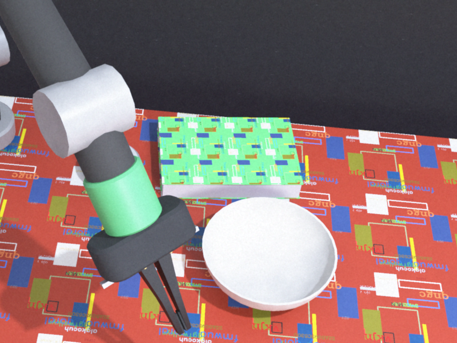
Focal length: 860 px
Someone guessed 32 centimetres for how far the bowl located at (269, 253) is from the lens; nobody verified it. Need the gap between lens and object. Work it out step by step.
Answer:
Actual span: about 18.1 cm
Edge pixels: (203, 254), (336, 254)
Span in pixels = 336 - 203 = 133 px
Depth = focal length * actual span / span in pixels = 860 * 18.1 / 133 = 117.0 cm
